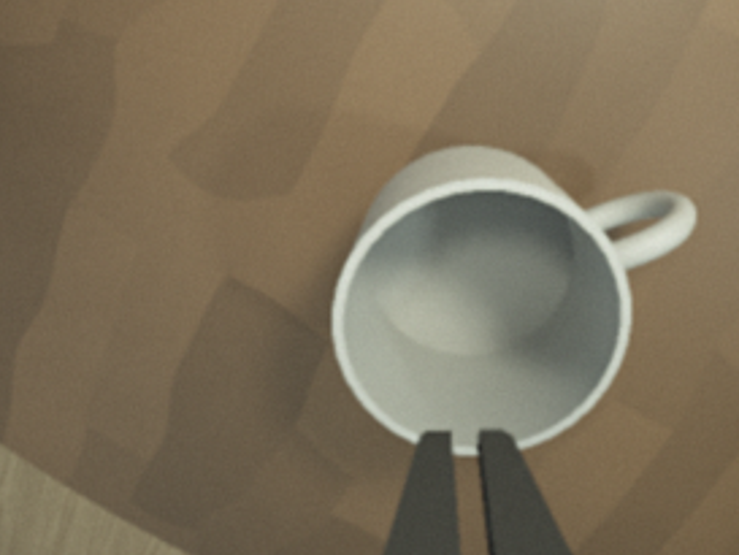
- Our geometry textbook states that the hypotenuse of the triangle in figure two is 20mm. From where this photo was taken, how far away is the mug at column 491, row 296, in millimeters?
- 270mm
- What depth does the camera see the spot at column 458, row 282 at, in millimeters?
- 269mm
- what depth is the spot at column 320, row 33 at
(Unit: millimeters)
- 246mm
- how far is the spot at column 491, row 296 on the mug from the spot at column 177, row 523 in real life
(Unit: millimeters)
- 210mm
